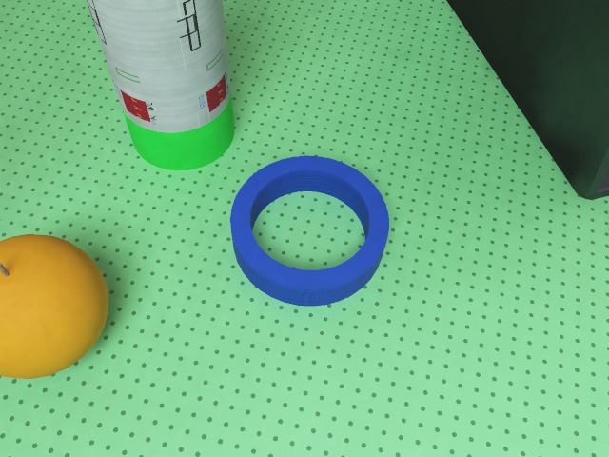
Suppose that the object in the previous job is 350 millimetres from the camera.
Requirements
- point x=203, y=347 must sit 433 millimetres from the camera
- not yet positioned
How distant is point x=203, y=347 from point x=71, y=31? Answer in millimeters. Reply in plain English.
Close to 309 millimetres.
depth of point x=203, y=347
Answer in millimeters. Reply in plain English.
Roughly 341 millimetres.
